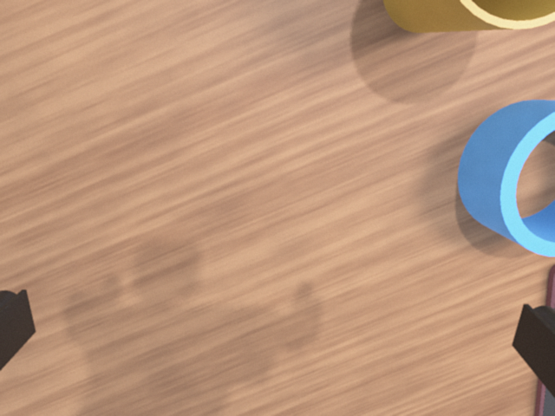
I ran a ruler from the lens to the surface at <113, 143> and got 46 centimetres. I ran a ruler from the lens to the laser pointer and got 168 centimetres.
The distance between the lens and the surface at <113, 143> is 46 centimetres.
